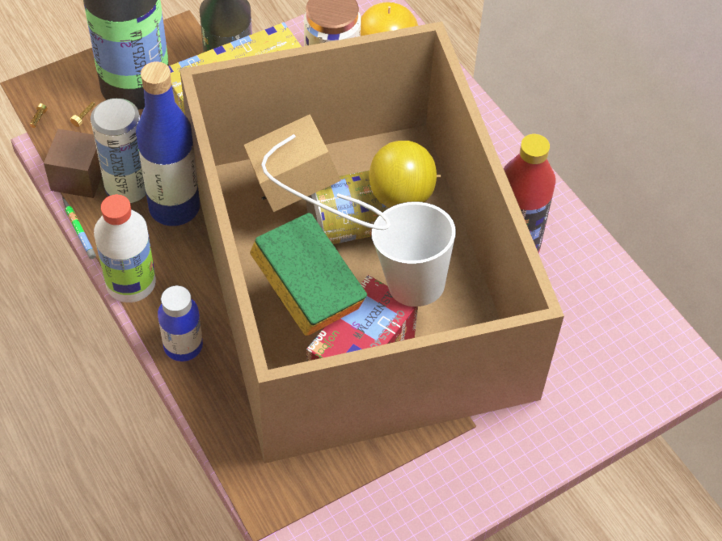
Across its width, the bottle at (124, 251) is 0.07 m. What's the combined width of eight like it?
Going by the figure you gave, it's 0.56 m.
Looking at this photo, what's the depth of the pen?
The pen has a depth from the camera of 2.05 m.
